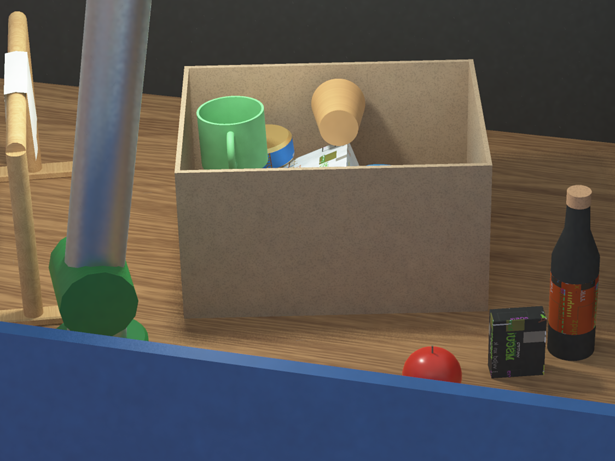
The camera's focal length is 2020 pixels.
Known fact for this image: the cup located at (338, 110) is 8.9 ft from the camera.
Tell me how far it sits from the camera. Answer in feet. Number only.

8.9

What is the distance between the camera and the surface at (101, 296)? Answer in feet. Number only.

8.1

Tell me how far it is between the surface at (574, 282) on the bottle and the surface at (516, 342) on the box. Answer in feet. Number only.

0.3

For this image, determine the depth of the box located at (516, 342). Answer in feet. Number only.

8.2

